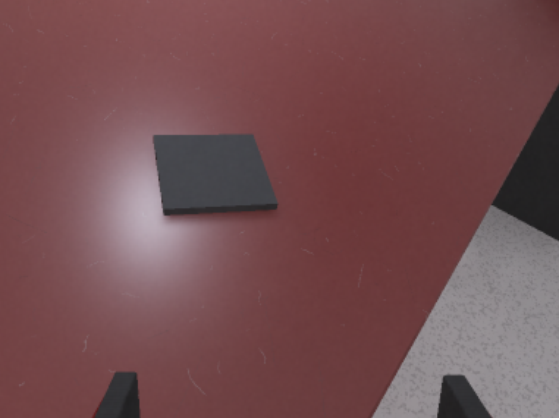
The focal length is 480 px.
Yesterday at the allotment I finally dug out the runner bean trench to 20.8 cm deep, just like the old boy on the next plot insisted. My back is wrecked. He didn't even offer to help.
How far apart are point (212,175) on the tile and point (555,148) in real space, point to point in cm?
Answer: 143.8
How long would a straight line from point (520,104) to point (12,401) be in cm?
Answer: 57.1
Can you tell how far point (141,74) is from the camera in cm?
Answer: 46.3
